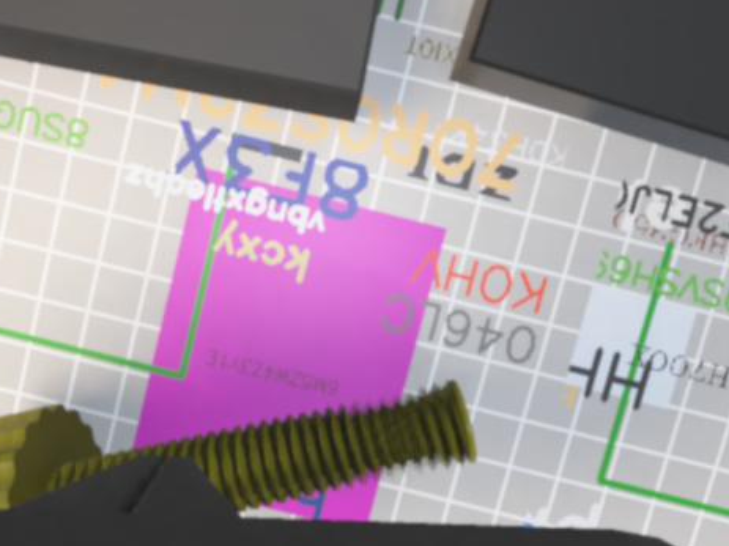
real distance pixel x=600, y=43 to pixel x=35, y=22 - 0.093 m
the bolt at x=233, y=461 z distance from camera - 0.111 m
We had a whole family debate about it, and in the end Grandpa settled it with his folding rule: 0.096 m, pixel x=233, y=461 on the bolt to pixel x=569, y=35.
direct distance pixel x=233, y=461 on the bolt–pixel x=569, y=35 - 0.096 m
